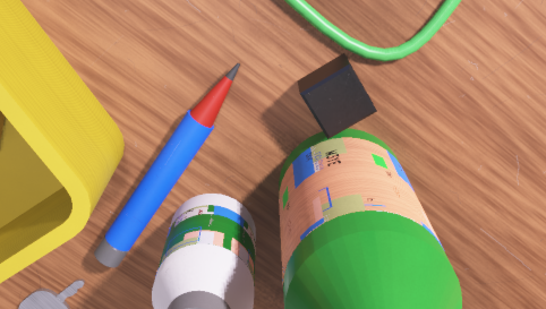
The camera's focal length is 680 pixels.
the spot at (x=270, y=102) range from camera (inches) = 13.7
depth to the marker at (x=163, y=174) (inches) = 13.6
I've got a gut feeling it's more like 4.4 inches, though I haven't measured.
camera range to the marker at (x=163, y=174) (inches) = 13.6
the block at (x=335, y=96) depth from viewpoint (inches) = 12.6
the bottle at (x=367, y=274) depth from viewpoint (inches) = 9.2
